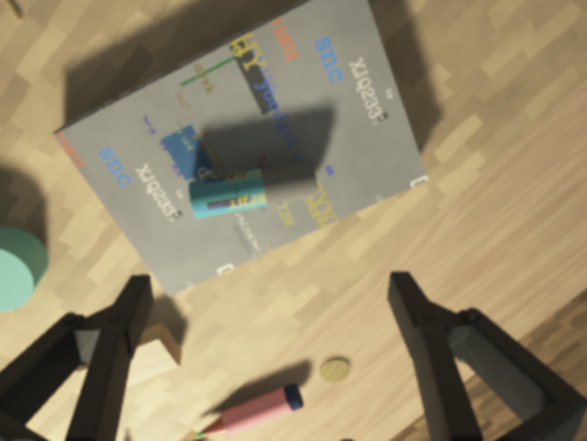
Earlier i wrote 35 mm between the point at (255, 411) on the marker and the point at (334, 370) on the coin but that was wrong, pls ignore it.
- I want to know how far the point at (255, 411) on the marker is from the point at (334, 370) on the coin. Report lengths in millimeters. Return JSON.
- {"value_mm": 69}
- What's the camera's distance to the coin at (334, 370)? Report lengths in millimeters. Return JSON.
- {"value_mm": 361}
